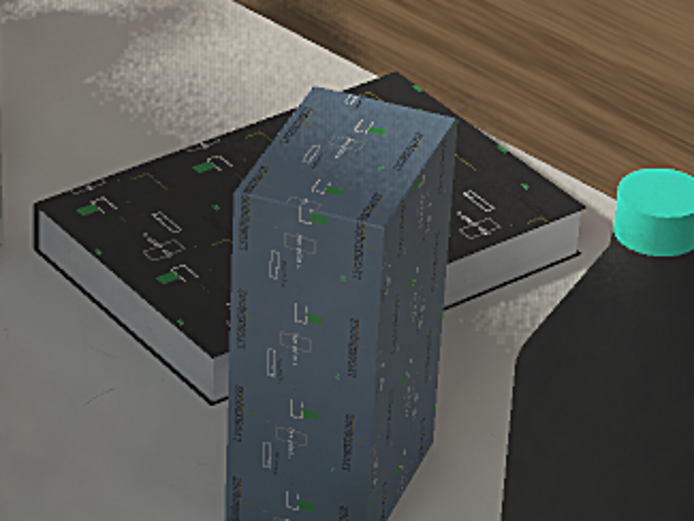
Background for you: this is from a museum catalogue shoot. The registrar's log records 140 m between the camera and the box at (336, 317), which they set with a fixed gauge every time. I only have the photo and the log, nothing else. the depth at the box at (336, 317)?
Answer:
I think there's been a mix-up: it looks like 135 cm, not 140 m.
